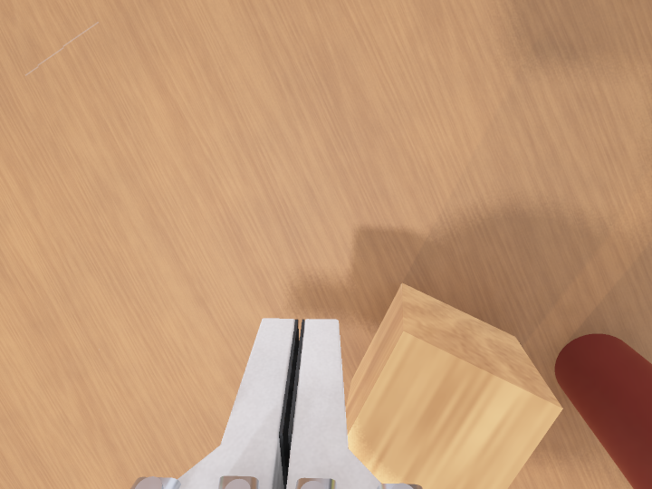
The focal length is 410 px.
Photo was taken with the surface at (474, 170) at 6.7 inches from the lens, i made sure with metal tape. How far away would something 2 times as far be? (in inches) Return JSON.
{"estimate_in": 13.4}
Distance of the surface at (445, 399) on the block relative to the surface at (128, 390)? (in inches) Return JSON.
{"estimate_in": 6.8}
